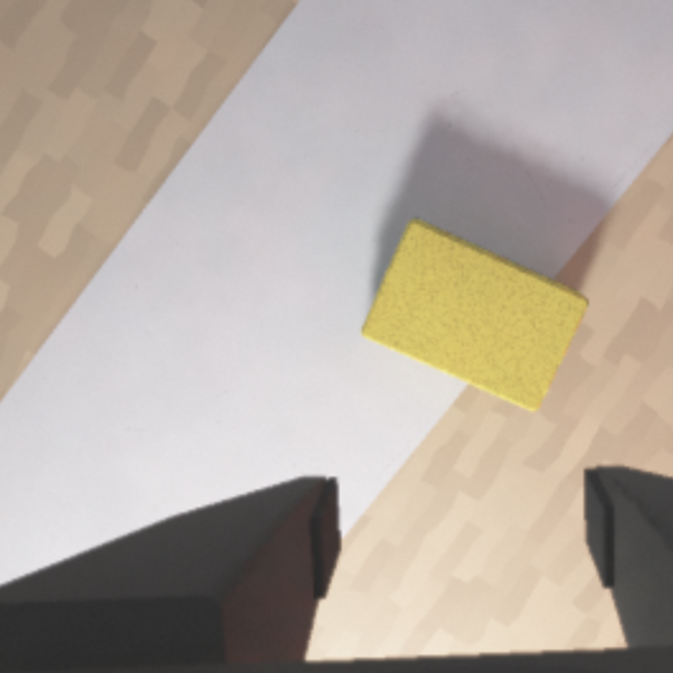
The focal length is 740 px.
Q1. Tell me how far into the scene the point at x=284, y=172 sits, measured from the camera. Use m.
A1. About 0.438 metres.

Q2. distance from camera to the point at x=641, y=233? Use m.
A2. Its depth is about 0.411 metres.

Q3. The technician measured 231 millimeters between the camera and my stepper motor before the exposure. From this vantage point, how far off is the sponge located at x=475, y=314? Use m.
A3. It's about 0.404 metres away.

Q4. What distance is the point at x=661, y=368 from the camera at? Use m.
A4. Approximately 0.425 metres.

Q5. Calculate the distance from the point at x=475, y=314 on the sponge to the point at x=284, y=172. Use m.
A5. My estimate is 0.14 metres.

